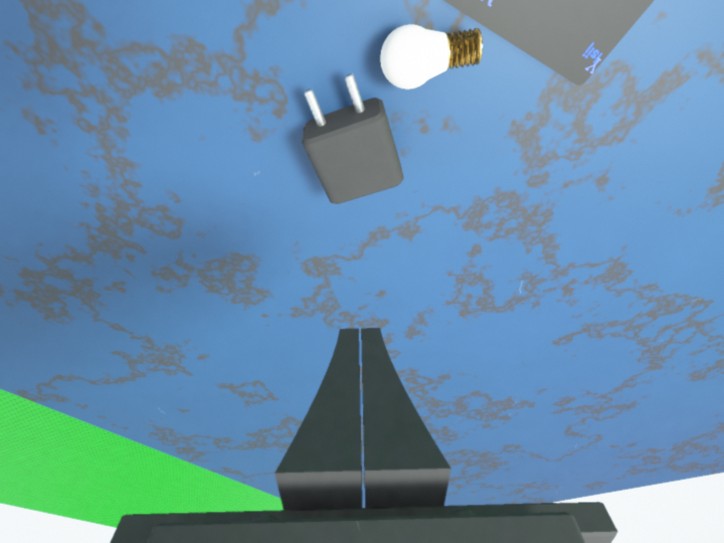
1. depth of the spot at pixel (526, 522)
roughly 6.3 centimeters
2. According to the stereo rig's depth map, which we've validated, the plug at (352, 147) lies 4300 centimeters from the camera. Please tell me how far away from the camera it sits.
About 17.9 centimeters, going by the photo. Is 4300 centimeters a typo?
